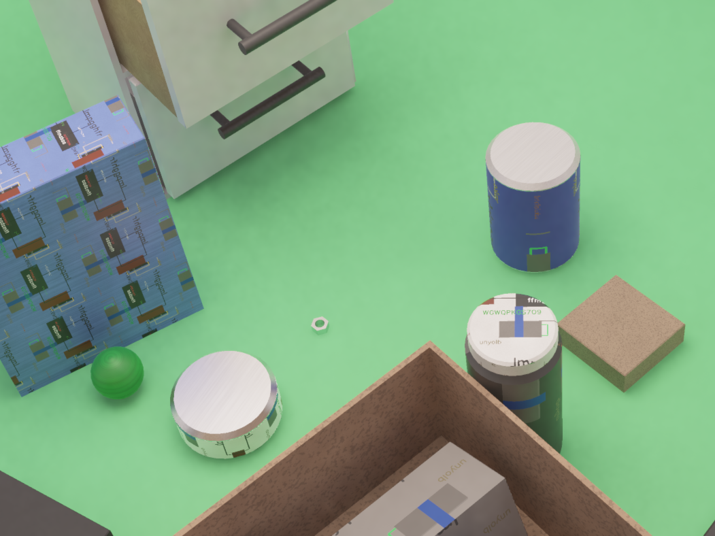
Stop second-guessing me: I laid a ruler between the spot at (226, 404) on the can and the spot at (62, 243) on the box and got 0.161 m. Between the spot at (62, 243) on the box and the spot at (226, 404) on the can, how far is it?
0.161 m.
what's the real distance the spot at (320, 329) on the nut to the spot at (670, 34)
0.424 m.
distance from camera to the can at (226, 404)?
0.94 m.
